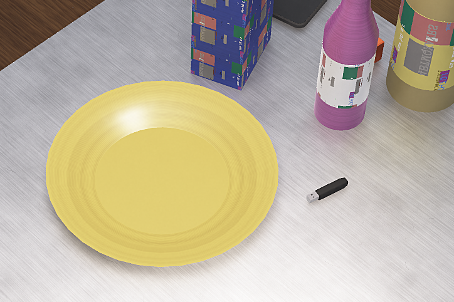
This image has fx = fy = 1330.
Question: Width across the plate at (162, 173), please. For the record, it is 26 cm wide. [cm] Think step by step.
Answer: Physical size ≈ 26.0 cm (from the question)
So the width is 26.0 cm.
